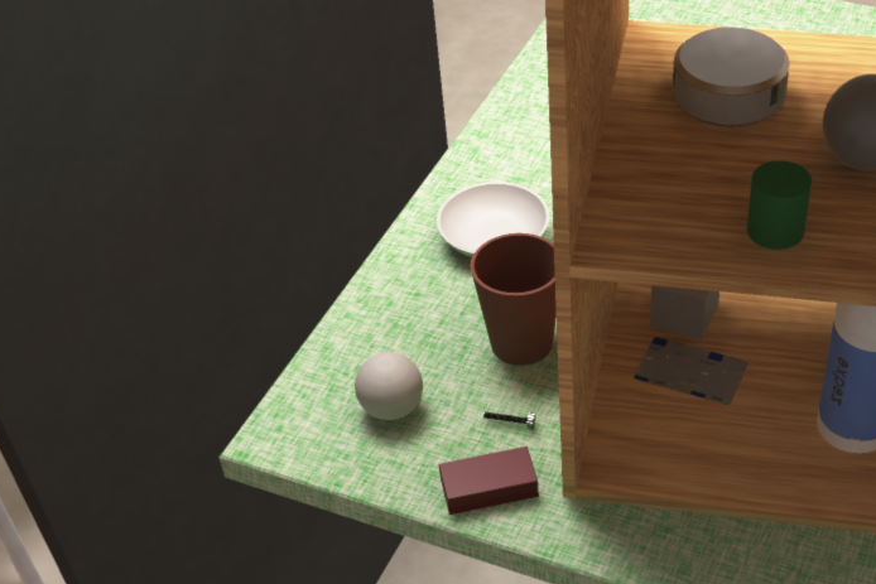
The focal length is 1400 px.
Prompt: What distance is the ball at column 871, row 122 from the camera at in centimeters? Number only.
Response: 93.9

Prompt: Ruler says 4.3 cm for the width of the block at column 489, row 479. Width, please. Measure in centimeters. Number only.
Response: 4.3

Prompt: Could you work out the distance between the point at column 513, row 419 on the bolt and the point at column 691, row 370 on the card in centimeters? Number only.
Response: 16.1

